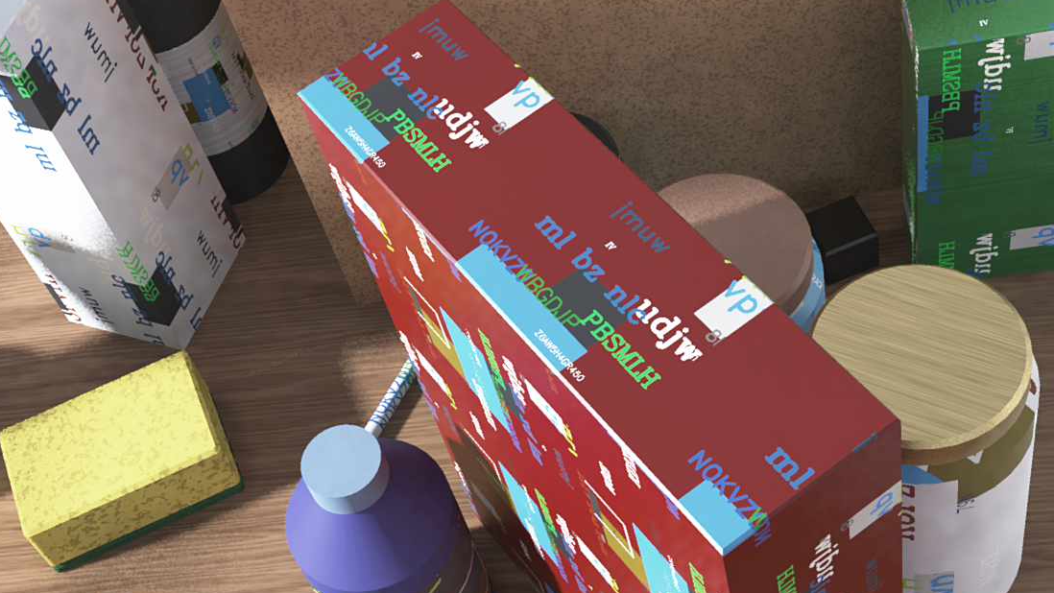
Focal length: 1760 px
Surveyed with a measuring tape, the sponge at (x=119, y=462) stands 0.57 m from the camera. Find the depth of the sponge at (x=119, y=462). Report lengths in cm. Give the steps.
Depth = 57.0 cm (given)
No estimate is needed, so the answer is 57.0 cm.
